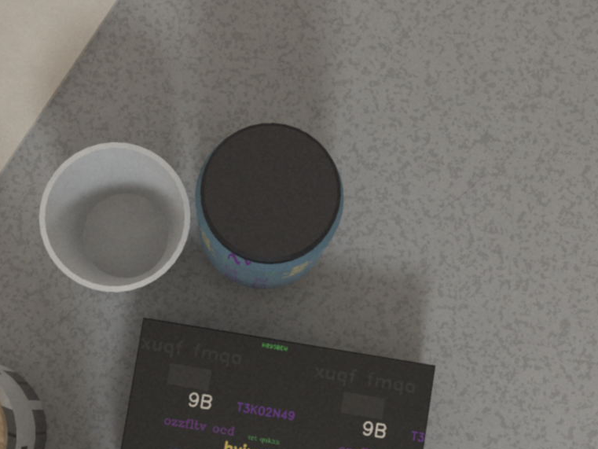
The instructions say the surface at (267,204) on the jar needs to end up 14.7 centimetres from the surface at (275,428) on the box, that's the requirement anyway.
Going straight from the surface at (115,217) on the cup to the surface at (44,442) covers 13.7 centimetres.
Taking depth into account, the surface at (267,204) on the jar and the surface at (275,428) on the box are 13.2 centimetres apart.
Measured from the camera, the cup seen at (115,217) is 77.4 centimetres away.
